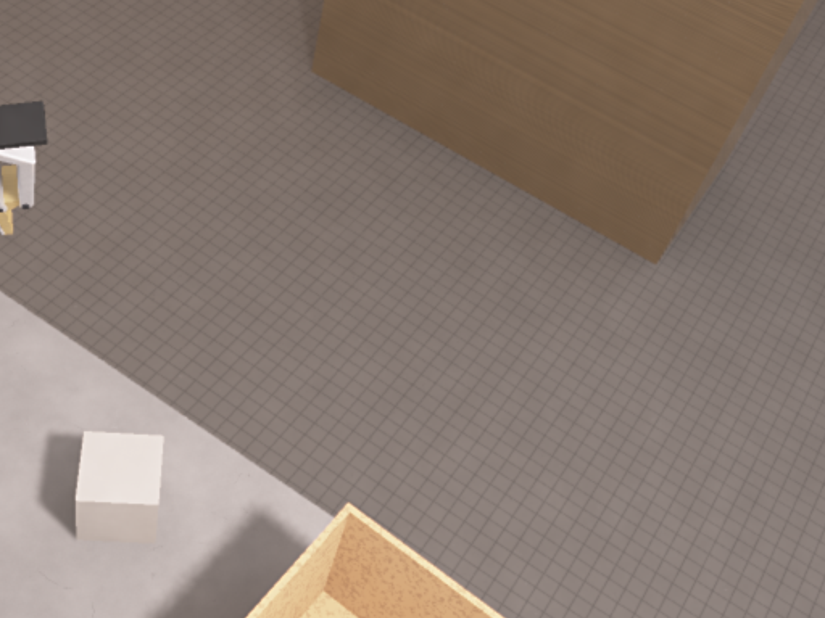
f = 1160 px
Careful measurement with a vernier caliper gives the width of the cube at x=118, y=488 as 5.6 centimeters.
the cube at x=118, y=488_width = 5.6 centimeters
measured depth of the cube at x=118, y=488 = 81.4 centimeters
